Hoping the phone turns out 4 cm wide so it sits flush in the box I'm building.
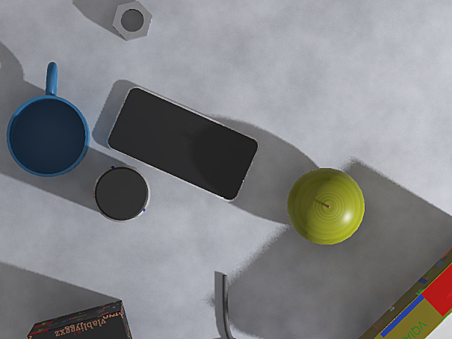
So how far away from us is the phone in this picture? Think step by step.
Physical size ≈ 7.4 cm
Edge pixels: (168, 174), (196, 112)
Size in the image = √((196 - 168)² + (174 - 112)²) = 68 px
Focal length ≈ 2200 px
Depth = focal length × physical size / size in the image = 2200 × 7.4 / 68 = 239.4 cm
